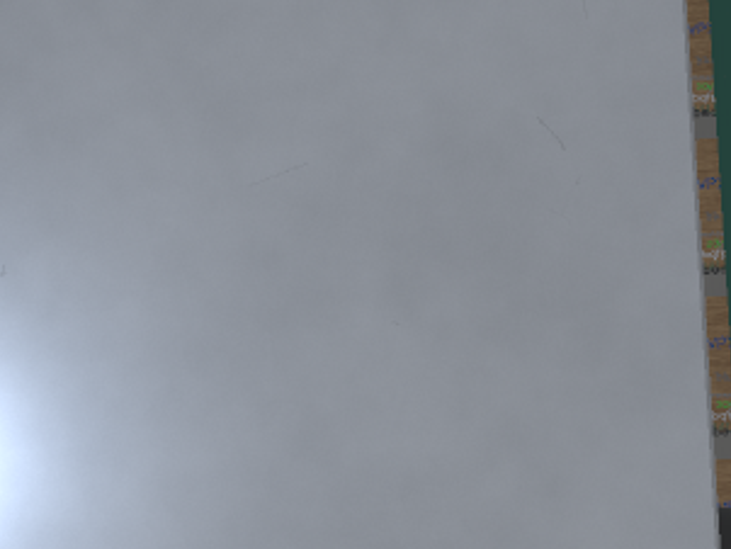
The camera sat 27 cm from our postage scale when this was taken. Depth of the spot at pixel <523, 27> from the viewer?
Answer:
31.2 cm
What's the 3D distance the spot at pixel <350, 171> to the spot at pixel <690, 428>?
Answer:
13.3 cm
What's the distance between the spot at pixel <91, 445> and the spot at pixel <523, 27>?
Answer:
19.5 cm
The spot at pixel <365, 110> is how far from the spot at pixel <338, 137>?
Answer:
1.2 cm
